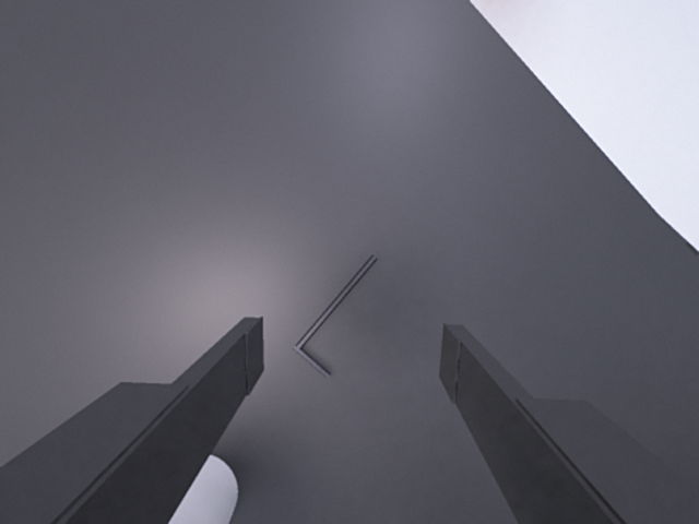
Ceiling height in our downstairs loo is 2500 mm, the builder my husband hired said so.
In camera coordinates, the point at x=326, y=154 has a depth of 178 mm.
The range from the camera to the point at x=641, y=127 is 925 mm.
